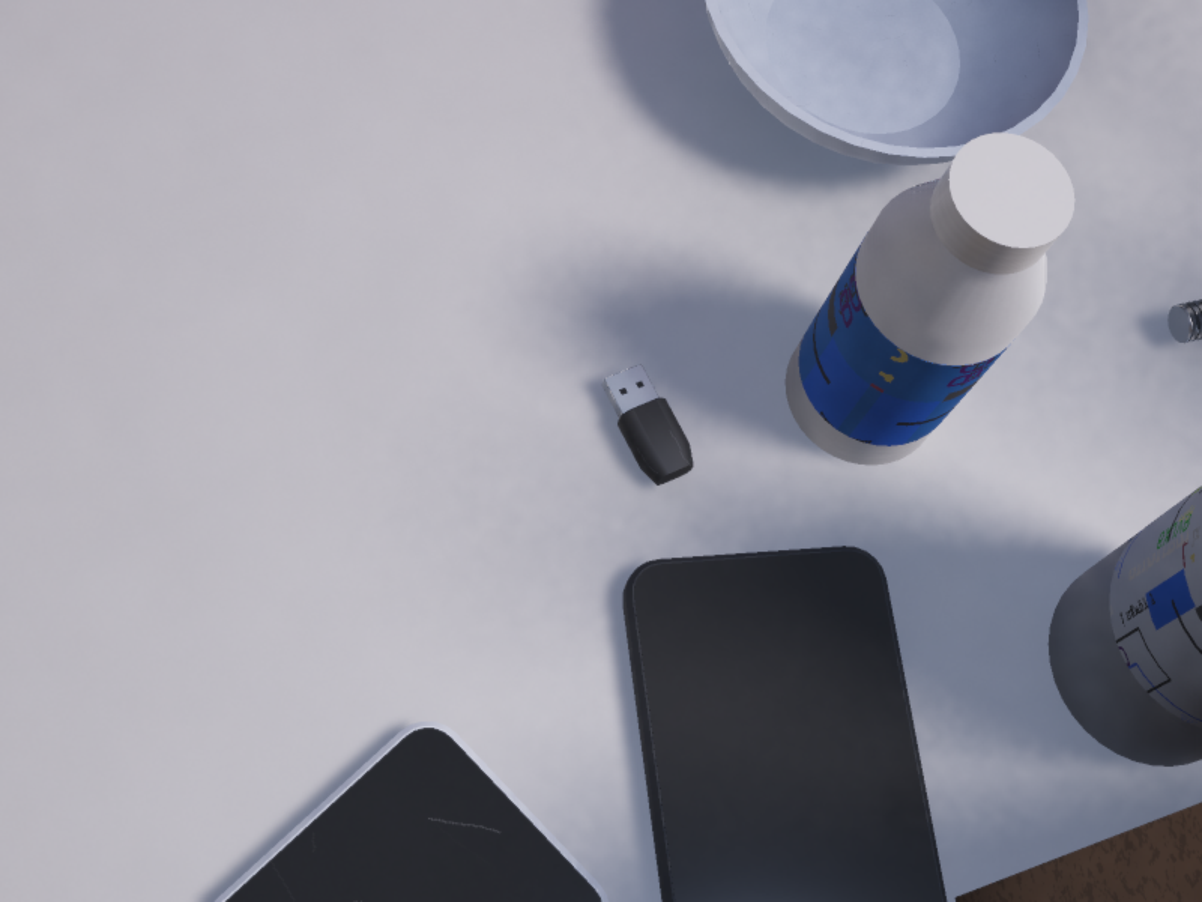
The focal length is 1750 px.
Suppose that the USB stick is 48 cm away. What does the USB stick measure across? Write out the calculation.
Distance = 48.0 cm (given)
Edges: (623, 437), (671, 412)
Span in pixels = √((671 - 623)² + (437 - 412)²) = 54 px
Physical span = distance × span in pixels / focal length = 48.0 × 54 / 1750 = 1.5 cm
